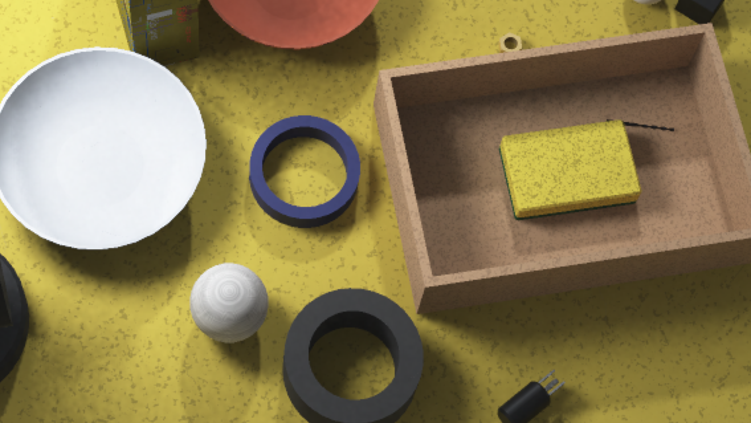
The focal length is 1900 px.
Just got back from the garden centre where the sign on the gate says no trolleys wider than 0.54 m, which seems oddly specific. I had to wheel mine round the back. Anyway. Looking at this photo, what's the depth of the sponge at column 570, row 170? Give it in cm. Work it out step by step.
True size ≈ 11.4 cm
Edge pixels: (506, 178), (633, 160)
Apparent size = √((633 - 506)² + (178 - 160)²) = 128 px
Depth = focal length · true size / apparent size = 1900 · 11.4 / 128 = 169.2 cm
